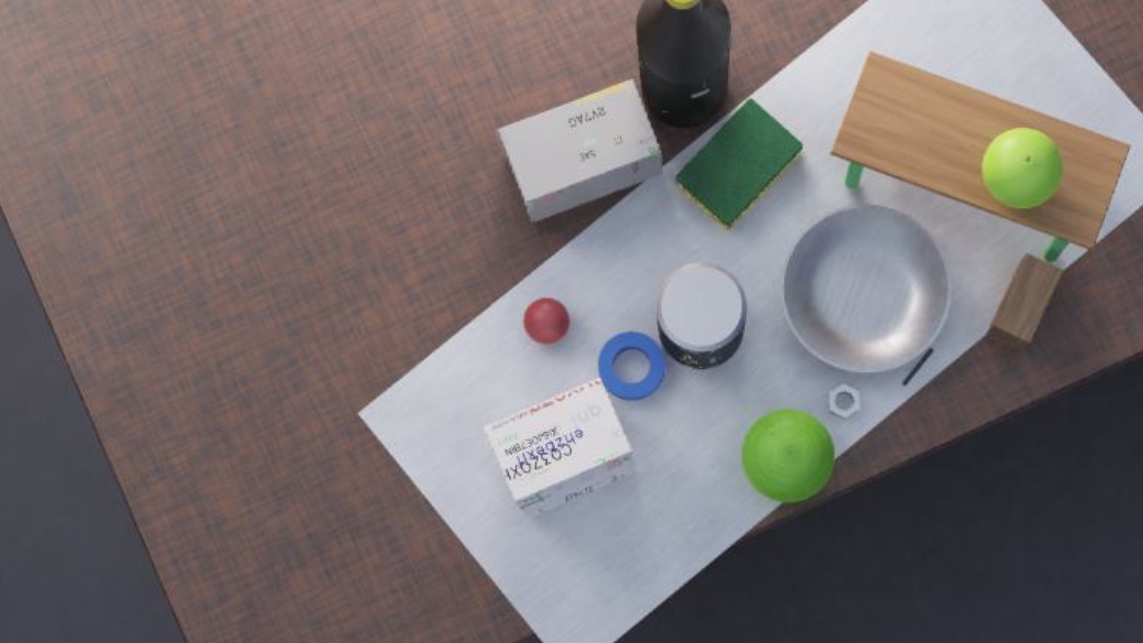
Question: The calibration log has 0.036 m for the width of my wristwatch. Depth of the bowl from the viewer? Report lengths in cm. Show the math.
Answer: Physical size ≈ 14.4 cm
Edges: (806, 228), (925, 348)
Apparent size = √((925 − 806)² + (348 − 228)²) = 169 px
Focal length ≈ 2440 px
Distance = focal length × physical size ÷ apparent size = 2440 × 14.4 ÷ 169 = 207.9 cm
